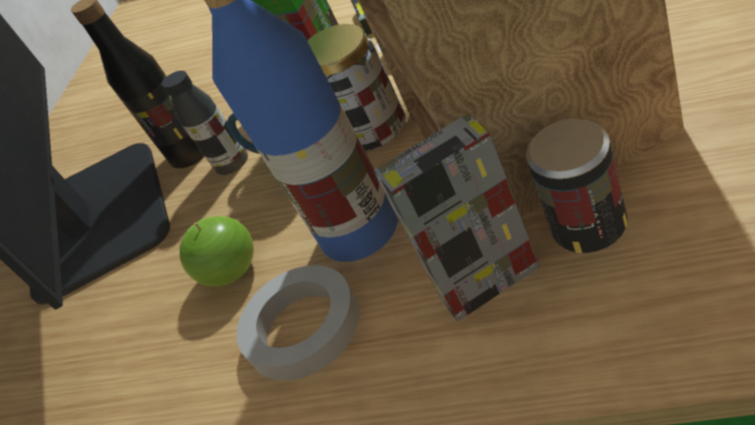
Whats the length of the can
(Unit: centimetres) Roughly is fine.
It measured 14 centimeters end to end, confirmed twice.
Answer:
14 centimeters end to end.
